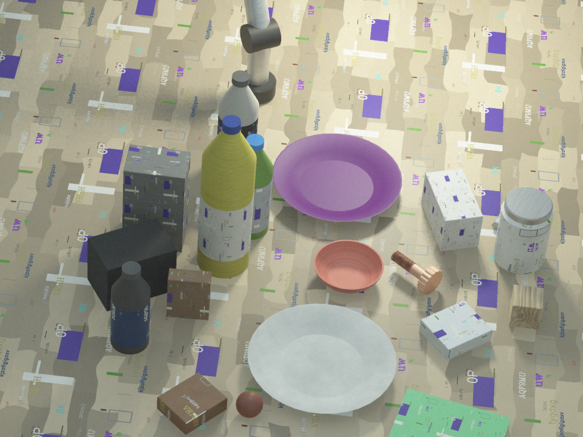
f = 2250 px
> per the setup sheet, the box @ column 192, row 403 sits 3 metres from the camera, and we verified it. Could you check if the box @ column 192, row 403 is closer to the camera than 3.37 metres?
yes
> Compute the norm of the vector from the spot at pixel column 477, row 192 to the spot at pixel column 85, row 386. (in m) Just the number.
0.7
